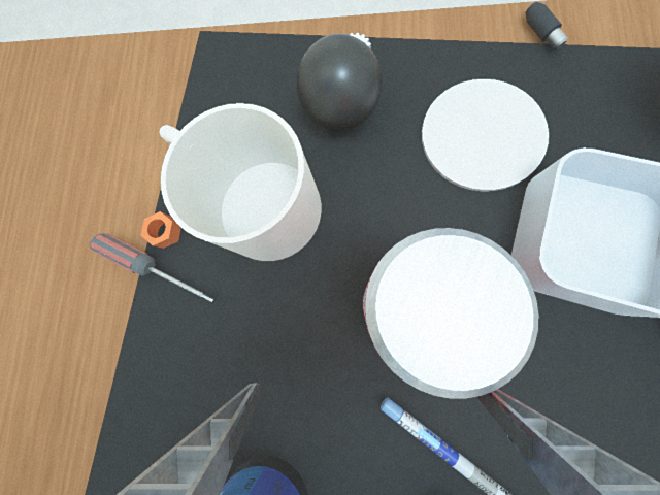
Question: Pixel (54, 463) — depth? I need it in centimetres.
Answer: approximately 24 cm

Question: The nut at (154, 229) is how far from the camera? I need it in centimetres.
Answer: approximately 26.1 cm

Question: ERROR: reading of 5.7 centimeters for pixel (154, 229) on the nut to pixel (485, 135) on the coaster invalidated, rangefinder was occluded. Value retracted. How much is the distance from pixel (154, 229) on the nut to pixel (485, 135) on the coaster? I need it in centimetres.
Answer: approximately 29.3 cm

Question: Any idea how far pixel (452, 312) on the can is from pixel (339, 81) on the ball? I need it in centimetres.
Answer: approximately 17.1 cm

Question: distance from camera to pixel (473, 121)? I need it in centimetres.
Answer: approximately 25 cm

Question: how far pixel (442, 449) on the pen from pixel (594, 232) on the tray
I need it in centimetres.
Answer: approximately 19.5 cm

